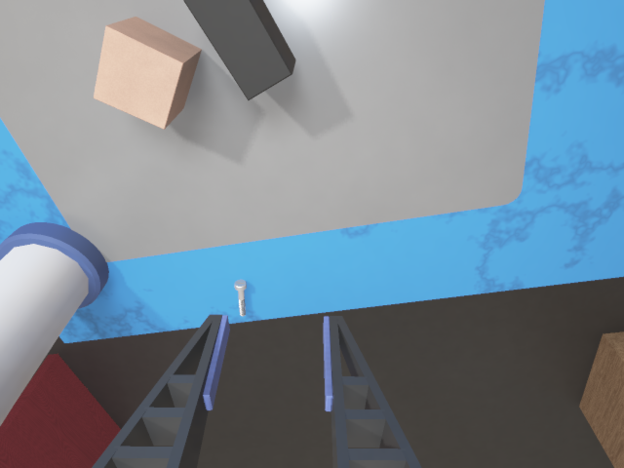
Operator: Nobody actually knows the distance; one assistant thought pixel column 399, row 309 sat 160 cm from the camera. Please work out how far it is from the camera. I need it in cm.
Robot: 171.2
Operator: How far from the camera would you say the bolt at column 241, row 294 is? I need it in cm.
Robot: 38.5
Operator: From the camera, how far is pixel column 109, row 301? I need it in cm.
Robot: 40.5
